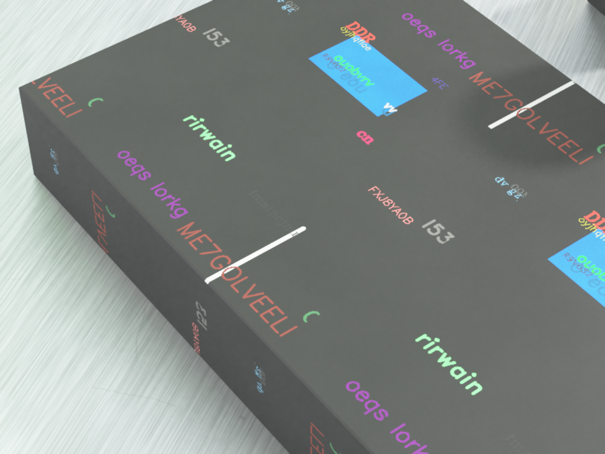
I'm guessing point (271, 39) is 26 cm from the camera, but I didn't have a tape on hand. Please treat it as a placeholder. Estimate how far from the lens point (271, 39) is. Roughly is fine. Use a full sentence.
Along the camera's viewing axis, point (271, 39) is 69 cm out.
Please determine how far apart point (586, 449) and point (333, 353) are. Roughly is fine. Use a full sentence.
The distance from point (586, 449) to point (333, 353) is 10 cm.
